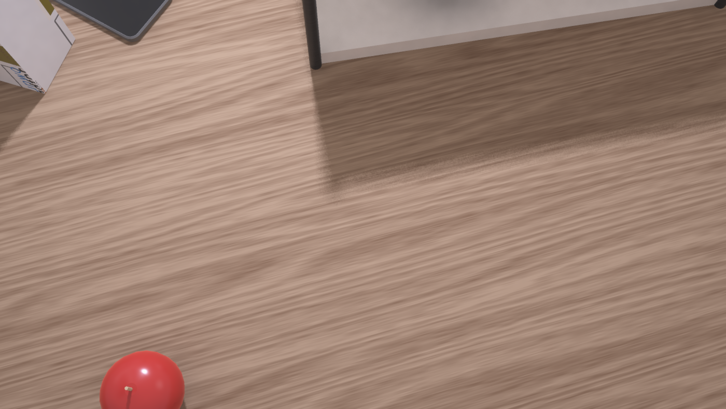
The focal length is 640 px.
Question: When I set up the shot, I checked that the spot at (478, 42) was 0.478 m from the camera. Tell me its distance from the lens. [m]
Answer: The spot at (478, 42) sits 0.478 m from the camera.

